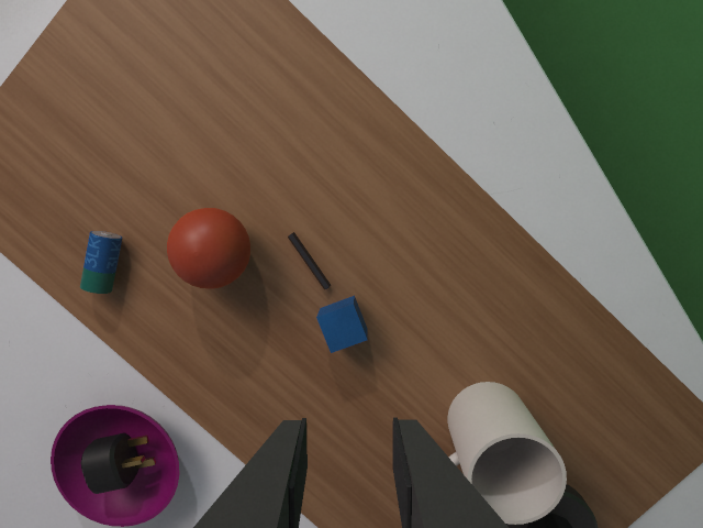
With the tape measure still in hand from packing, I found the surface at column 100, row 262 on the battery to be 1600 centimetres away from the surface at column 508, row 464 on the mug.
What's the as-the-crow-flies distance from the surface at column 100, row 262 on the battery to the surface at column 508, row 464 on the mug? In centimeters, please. Roughly 39.4 centimetres. The 1600 centimetres figure must have the wrong number or unit.
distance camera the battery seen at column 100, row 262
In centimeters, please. Around 44.3 centimetres
